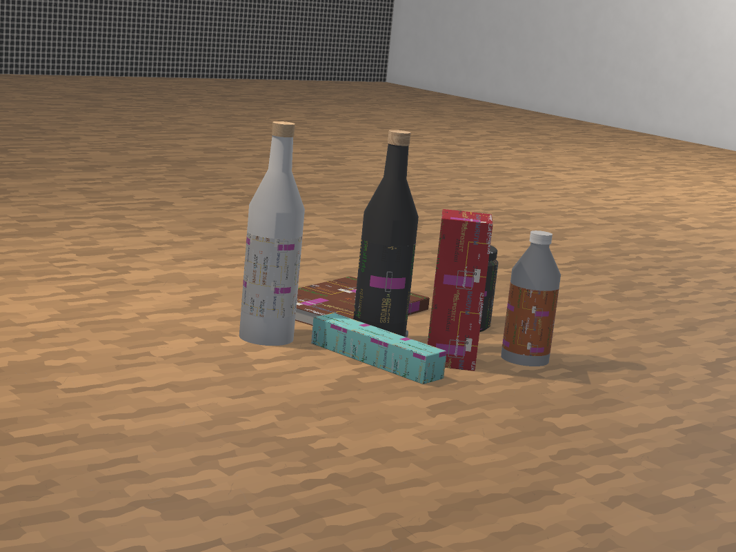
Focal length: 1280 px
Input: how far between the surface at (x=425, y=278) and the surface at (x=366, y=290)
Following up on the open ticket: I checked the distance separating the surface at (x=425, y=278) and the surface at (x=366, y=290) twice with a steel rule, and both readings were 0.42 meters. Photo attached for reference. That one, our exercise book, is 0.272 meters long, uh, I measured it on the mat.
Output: 0.42 meters
